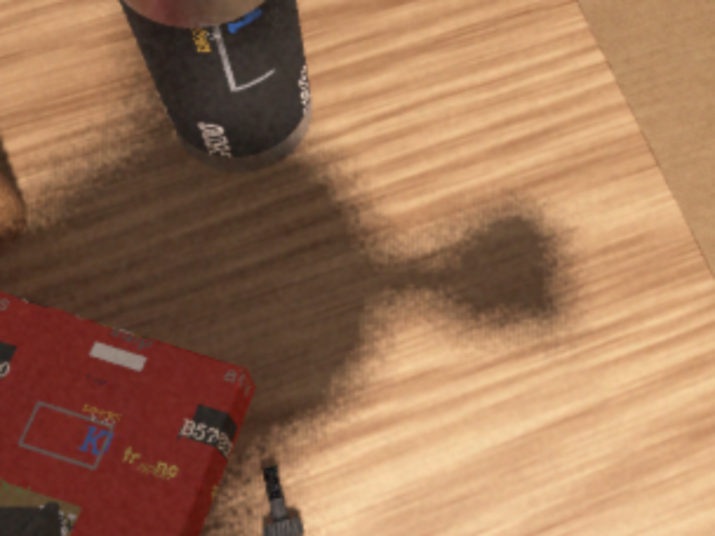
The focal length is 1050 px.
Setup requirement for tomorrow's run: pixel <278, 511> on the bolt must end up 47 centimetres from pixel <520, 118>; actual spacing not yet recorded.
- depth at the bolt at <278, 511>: 38.2 centimetres.
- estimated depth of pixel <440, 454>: 39.6 centimetres.
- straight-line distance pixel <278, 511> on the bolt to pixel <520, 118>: 18.9 centimetres.
